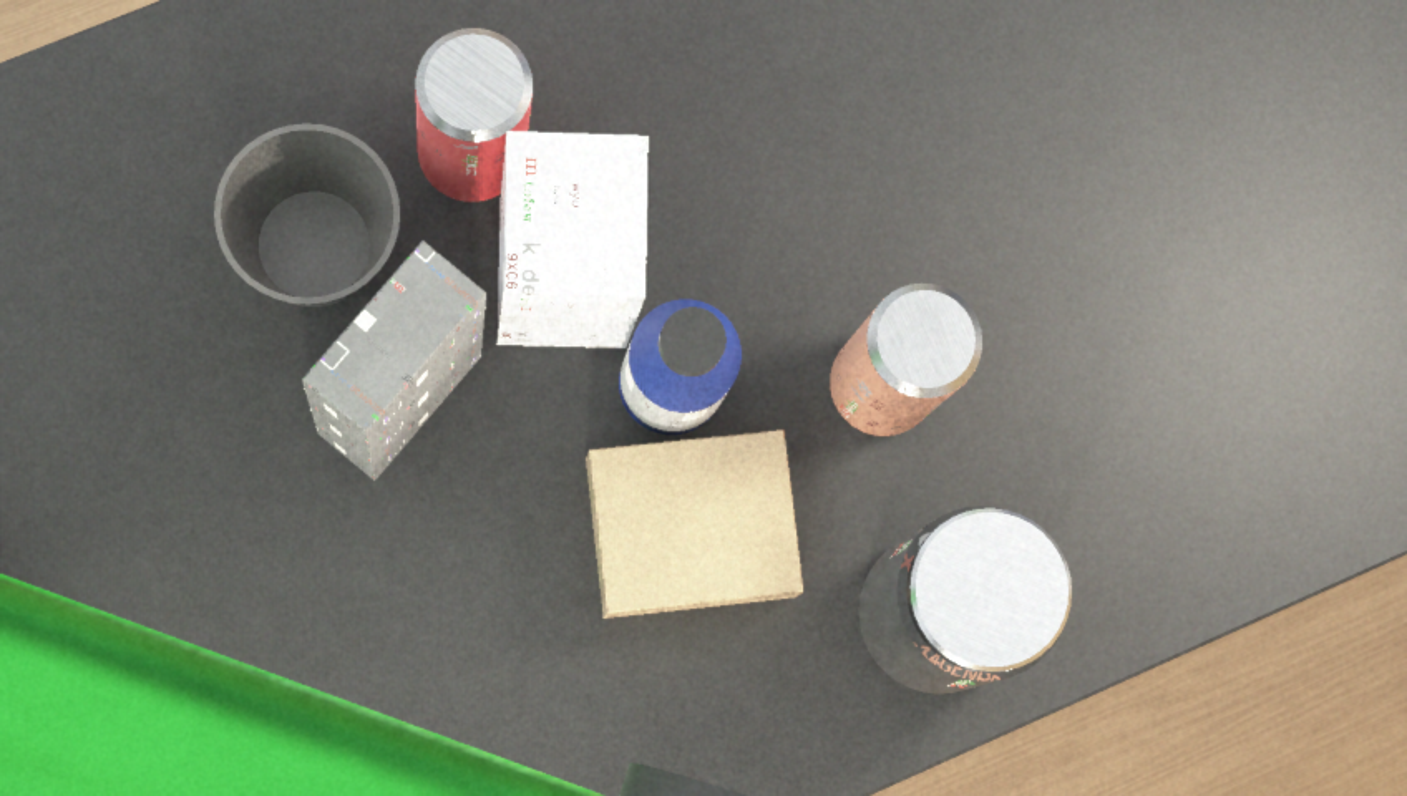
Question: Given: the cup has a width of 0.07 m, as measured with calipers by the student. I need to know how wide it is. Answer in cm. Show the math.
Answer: Physical span = 7.0 cm (from the question)
No estimate is needed, so the answer is 7.0 cm.
